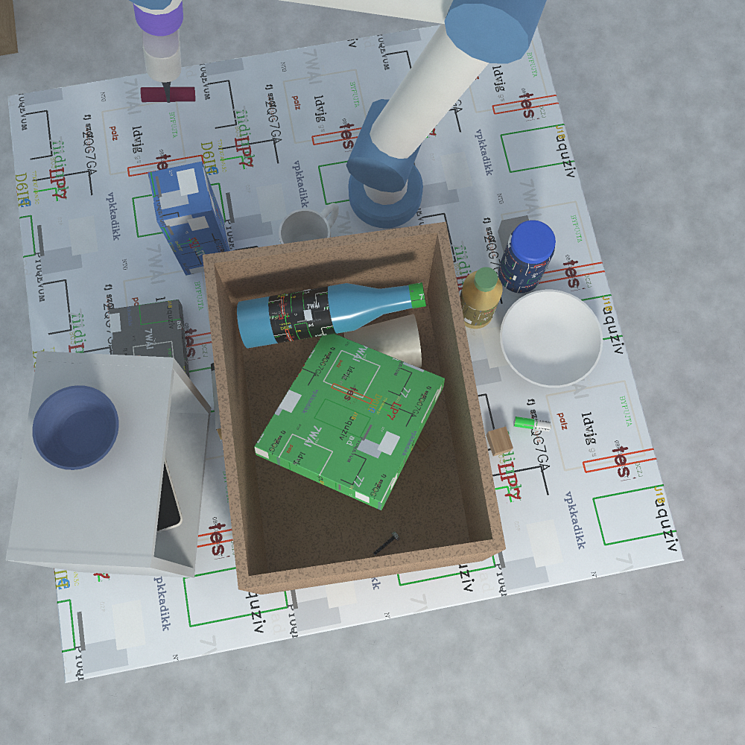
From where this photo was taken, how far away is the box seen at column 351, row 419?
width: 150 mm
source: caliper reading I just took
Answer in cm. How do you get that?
True span = 15.0 cm (from the question)
Opposite edges: (291, 386), (412, 447)
Apparent span = sqrt((412 - 291)**2 + (447 - 386)**2) = 136 px
Focal length ~ 910 px
Depth = focal length * true span / apparent span = 910 * 15.0 / 136 = 100.4 cm
